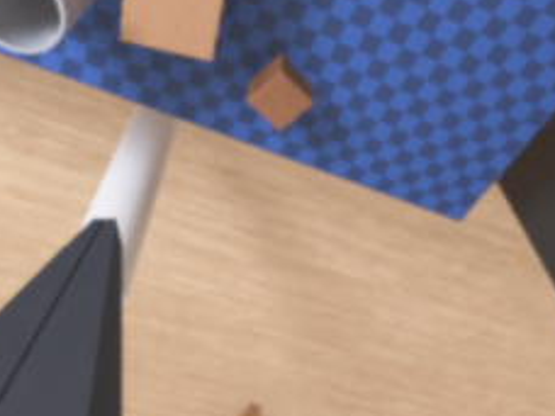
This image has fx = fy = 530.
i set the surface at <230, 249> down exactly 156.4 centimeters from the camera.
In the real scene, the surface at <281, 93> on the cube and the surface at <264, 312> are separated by 135.3 centimeters, point to point.
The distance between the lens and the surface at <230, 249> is 156.4 centimeters.
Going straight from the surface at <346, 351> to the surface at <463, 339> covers 40.3 centimeters.
